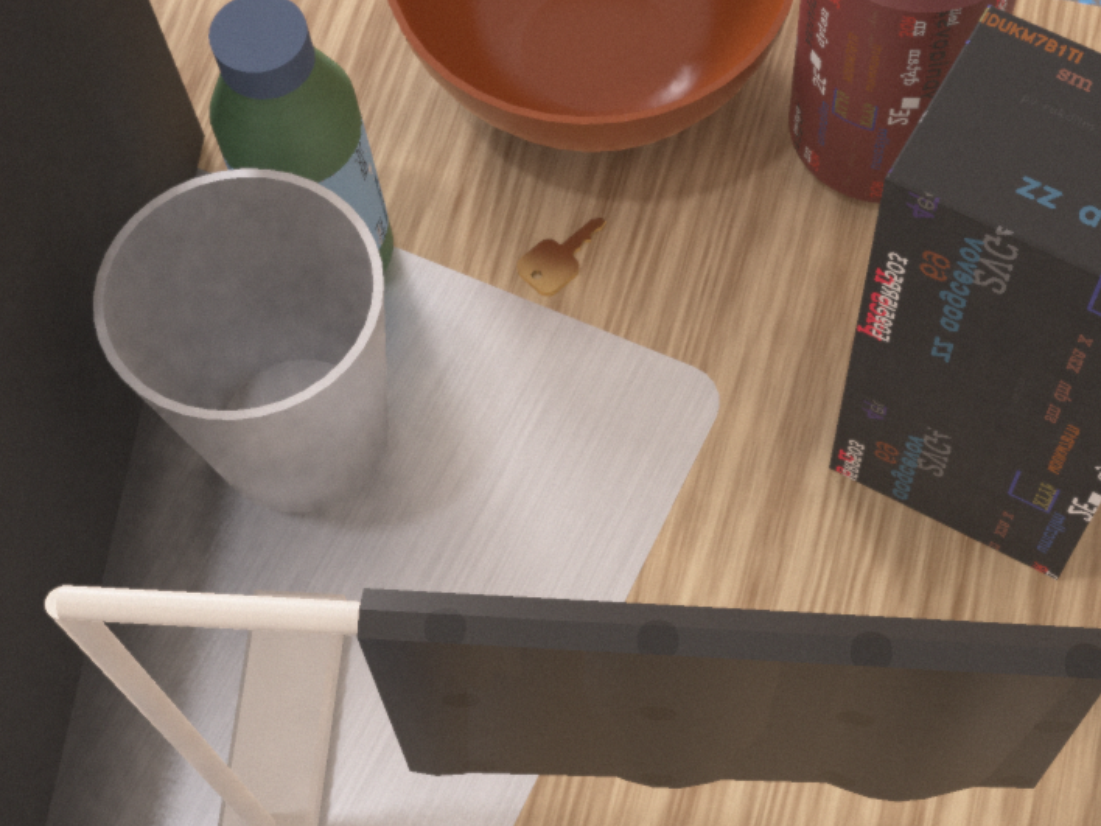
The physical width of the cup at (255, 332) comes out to 108 mm.
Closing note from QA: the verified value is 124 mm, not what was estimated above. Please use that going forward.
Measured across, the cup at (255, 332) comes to 124 mm.
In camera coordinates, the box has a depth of 528 mm.
